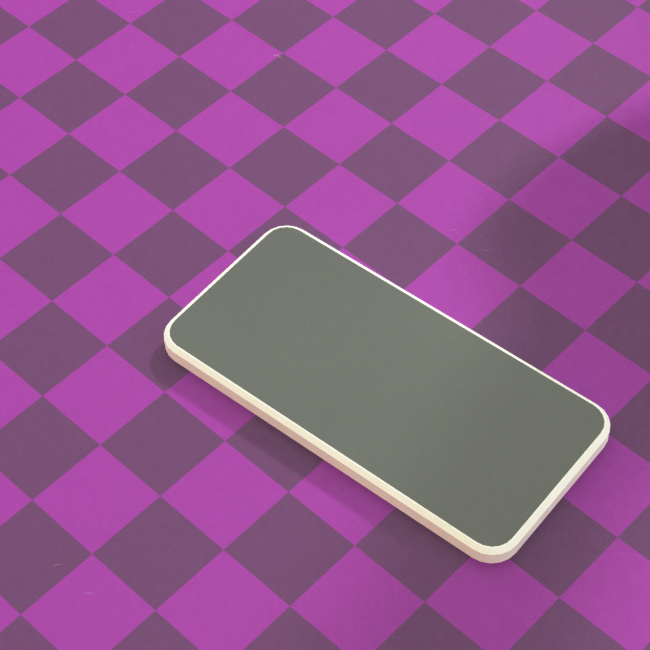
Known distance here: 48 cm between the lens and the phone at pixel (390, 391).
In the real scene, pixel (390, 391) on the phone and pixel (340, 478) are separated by 3 cm, point to point.
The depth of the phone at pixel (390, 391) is 48 cm.
